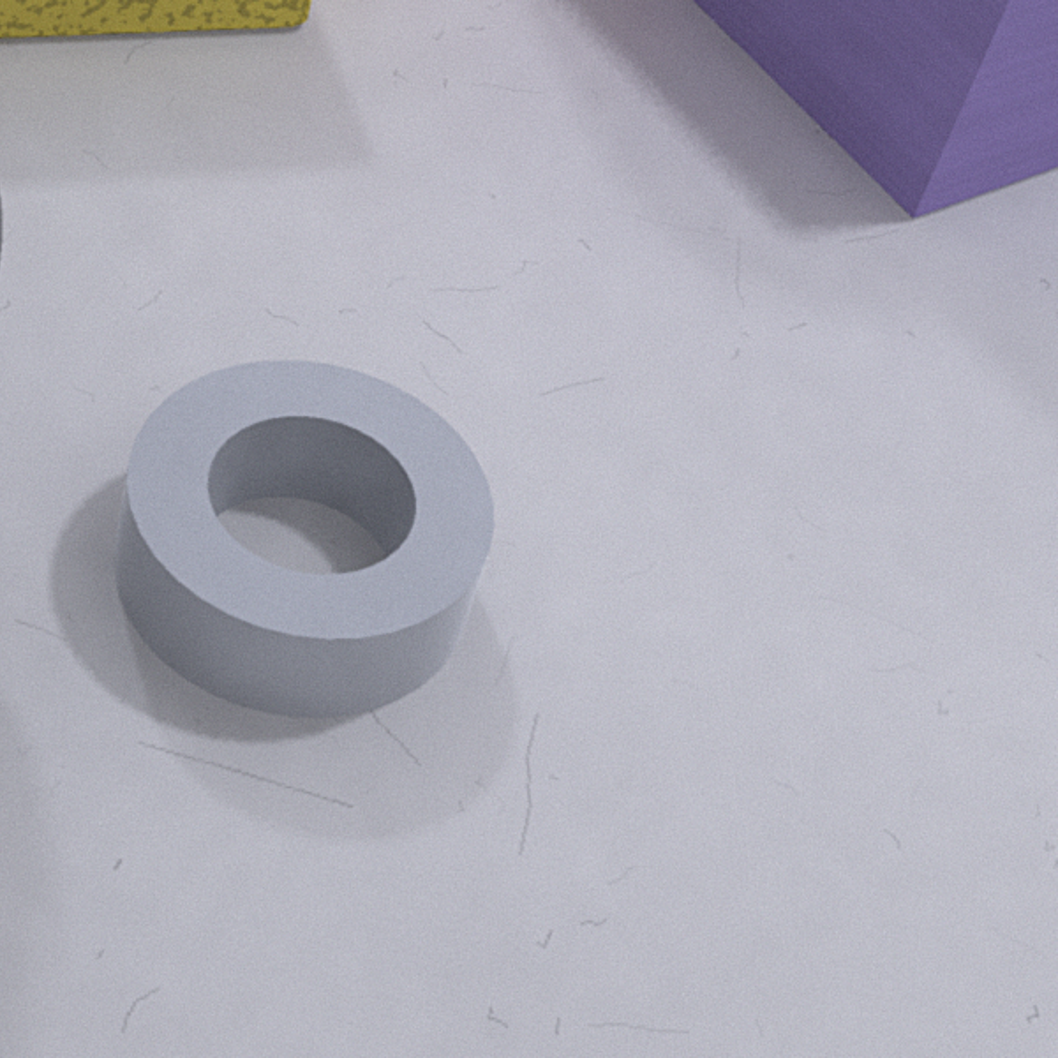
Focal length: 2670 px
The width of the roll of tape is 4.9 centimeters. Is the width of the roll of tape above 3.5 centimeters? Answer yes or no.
Yes

